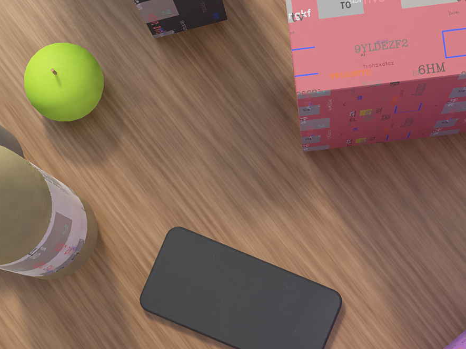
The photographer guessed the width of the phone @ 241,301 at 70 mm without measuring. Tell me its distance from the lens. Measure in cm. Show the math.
Real size ≈ 7.2 cm
Opposite edges: (223, 343), (258, 258)
Size in the image = sqrt((258 - 223)^2 + (343 - 258)^2) = 92 px
Focal length ≈ 1120 px
Distance = focal length * real size / size in the image = 1120 * 7.2 / 92 = 87.7 cm
